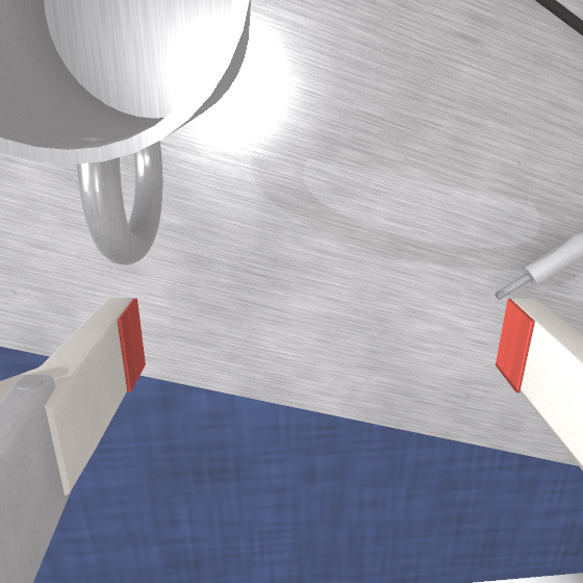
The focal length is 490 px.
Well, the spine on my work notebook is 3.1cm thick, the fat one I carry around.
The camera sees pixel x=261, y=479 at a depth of 27.9cm.
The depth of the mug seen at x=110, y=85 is 18.9cm.
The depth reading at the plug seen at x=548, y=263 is 22.9cm.
